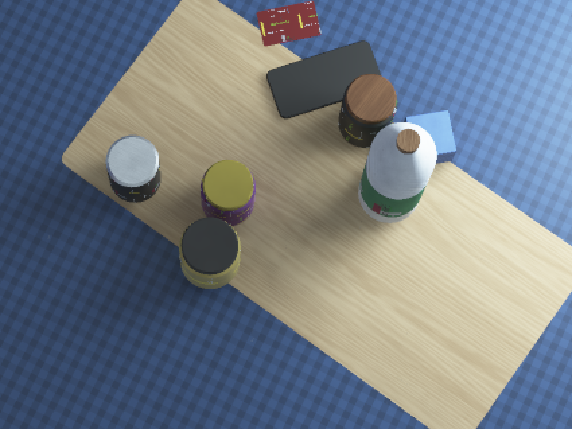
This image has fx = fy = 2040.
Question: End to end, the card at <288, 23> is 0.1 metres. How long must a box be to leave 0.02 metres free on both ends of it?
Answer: 0.14 metres

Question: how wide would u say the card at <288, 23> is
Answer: Approximately 0.06 metres

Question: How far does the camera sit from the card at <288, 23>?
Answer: Approximately 3.51 metres

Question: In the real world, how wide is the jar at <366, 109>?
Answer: Approximately 0.08 metres

